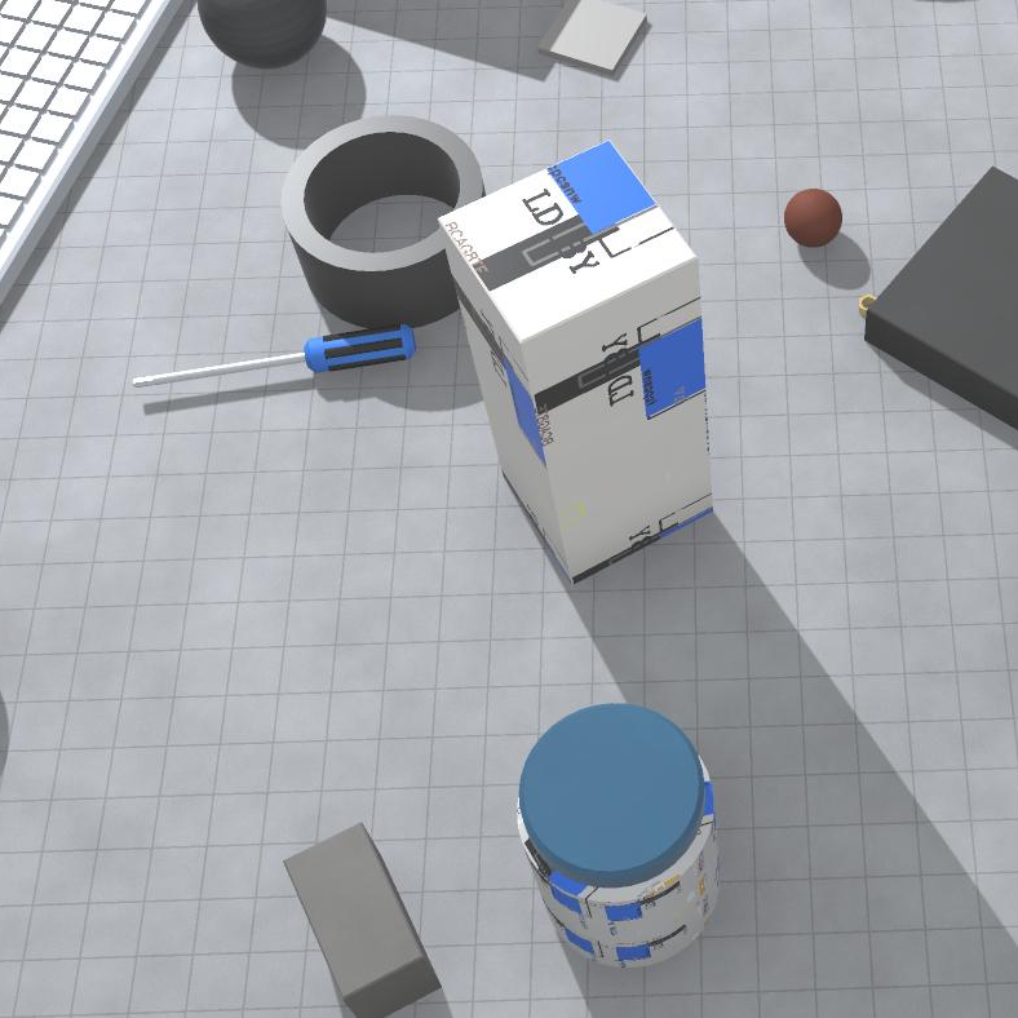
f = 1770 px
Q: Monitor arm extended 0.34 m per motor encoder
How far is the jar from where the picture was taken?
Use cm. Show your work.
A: Actual span ≈ 7.0 cm
Edge pixels: (531, 865), (714, 804)
Span in pixels = √((714 - 531)² + (865 - 804)²) = 193 px
Depth = focal length × actual span / span in pixels = 1770 × 7.0 / 193 = 64.2 cm
